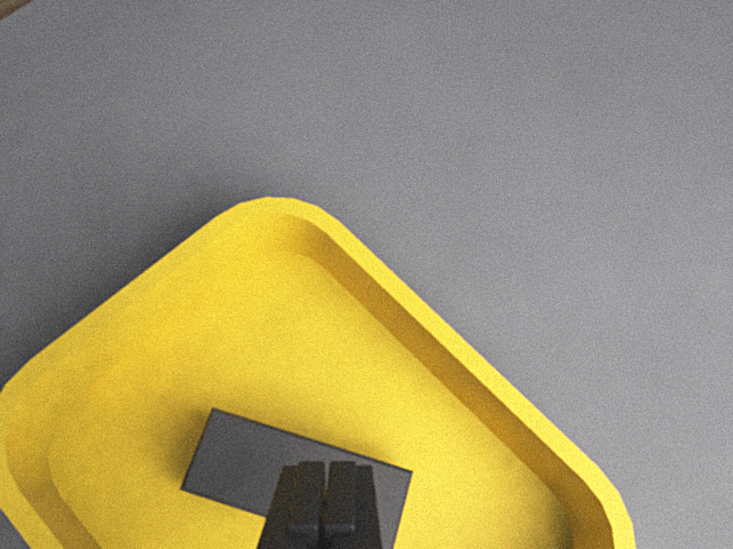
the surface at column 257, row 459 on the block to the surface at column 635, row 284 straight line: 6 inches.
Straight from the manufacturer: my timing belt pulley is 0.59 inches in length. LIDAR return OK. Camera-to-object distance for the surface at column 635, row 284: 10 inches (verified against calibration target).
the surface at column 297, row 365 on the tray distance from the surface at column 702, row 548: 6 inches.
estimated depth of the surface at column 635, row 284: 10 inches.
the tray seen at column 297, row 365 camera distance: 9 inches.
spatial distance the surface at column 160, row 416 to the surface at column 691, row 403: 8 inches.
